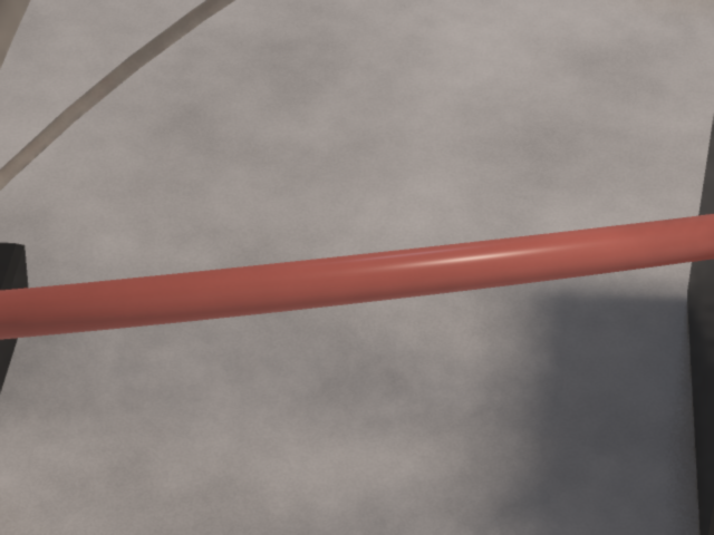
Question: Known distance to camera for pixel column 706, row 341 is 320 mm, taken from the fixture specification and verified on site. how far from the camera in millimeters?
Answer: Based on your figure, 320 mm.

